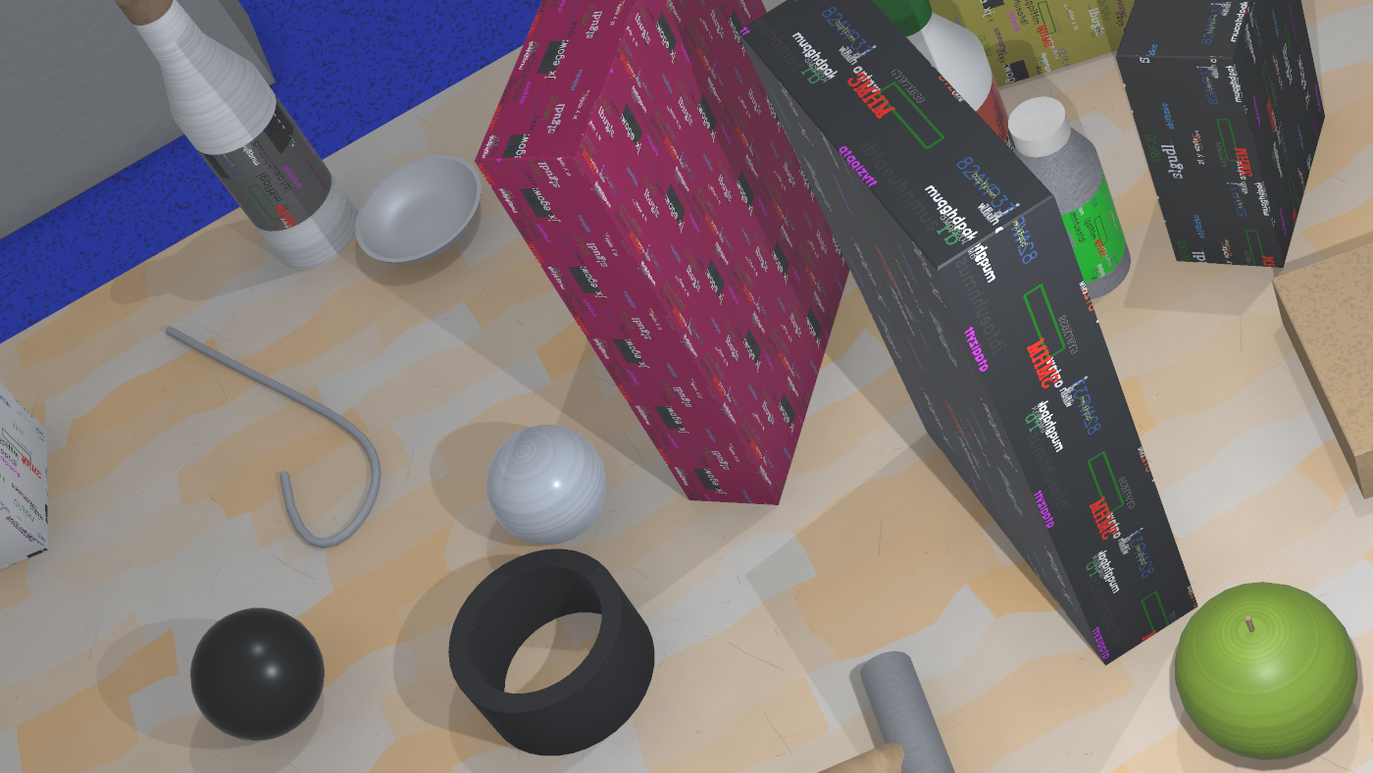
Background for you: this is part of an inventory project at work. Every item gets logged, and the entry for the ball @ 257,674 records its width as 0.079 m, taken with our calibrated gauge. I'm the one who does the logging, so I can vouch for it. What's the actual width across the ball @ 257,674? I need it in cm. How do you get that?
True span = 7.9 cm (your figure)
Answer: 7.9 cm
